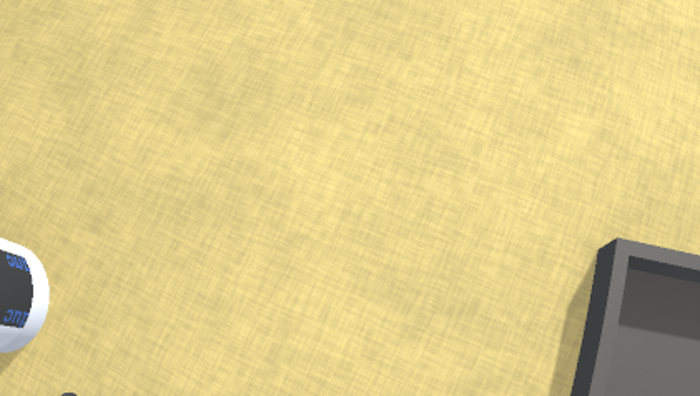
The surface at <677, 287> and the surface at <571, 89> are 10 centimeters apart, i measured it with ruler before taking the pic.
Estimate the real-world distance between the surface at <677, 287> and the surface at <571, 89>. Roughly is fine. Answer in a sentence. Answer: The surface at <677, 287> and the surface at <571, 89> are 10 centimeters apart.
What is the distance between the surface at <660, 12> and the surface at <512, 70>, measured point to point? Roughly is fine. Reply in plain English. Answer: Straight-line distance, the surface at <660, 12> to the surface at <512, 70>: 9 centimeters.
